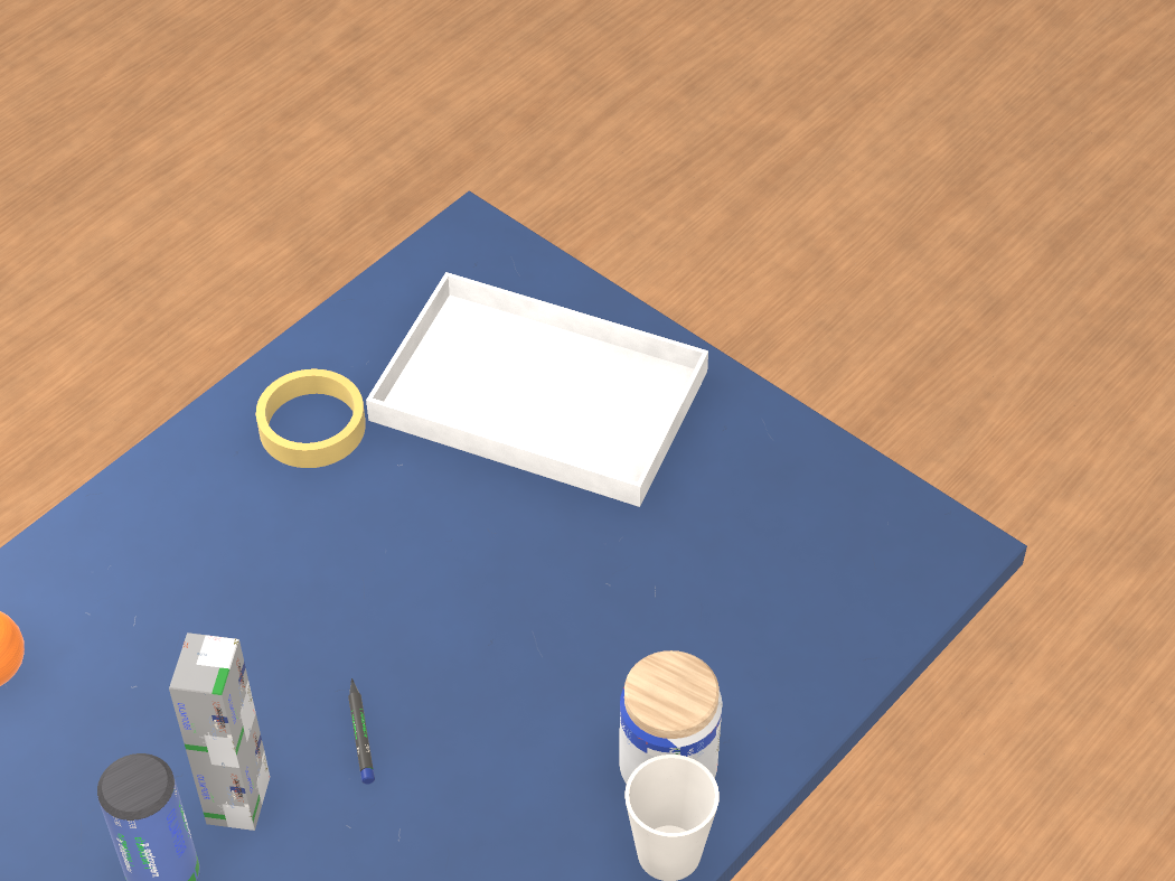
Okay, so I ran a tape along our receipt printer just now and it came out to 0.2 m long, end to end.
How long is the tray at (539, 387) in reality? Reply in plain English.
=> The longest visible dimension of the tray at (539, 387) is 0.26 m.
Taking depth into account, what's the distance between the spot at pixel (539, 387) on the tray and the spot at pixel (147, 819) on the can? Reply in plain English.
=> Going straight from the spot at pixel (539, 387) on the tray to the spot at pixel (147, 819) on the can covers 0.58 m.
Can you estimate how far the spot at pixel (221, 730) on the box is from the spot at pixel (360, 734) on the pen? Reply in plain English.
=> The spot at pixel (360, 734) on the pen and the spot at pixel (221, 730) on the box are 0.17 m apart.
